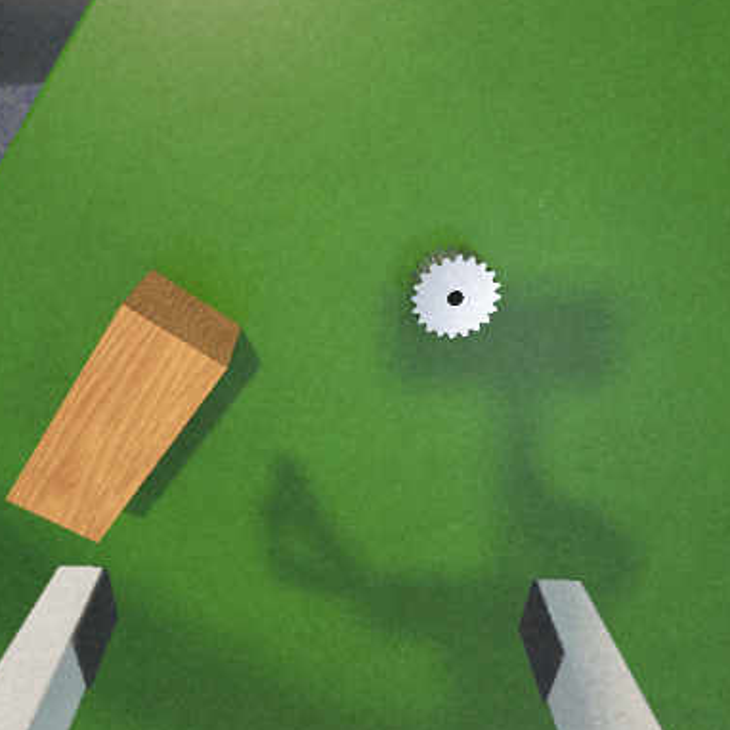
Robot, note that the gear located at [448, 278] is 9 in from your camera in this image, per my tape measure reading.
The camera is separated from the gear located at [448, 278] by 9 in.
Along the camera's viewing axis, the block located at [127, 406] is 9 in out.
